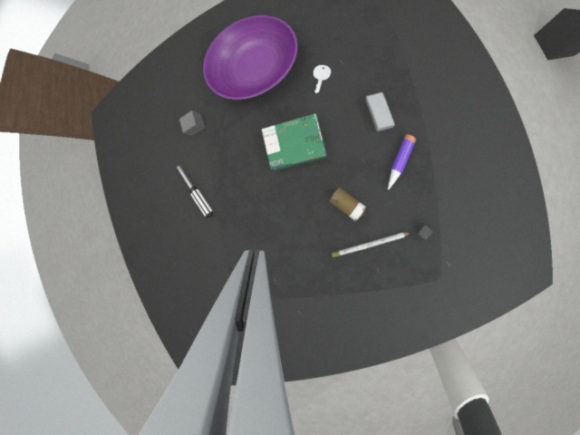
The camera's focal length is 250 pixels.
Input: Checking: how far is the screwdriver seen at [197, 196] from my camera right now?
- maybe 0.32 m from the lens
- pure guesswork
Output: about 0.415 m
